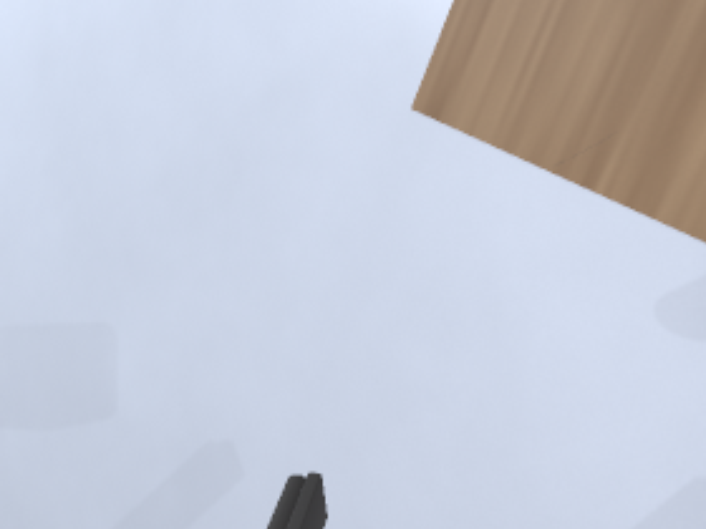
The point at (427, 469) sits 173 mm from the camera.
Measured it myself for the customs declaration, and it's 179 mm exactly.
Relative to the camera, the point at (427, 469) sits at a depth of 179 mm.
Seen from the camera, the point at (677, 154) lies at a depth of 141 mm.
